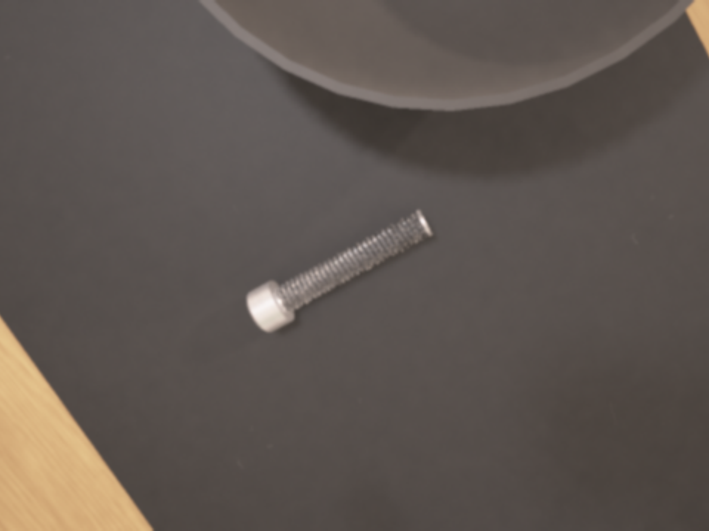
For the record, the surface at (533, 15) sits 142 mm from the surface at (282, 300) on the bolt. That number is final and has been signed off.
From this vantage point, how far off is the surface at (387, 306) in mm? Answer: 252 mm
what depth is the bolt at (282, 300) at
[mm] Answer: 241 mm
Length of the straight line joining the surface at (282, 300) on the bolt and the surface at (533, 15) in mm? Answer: 142 mm
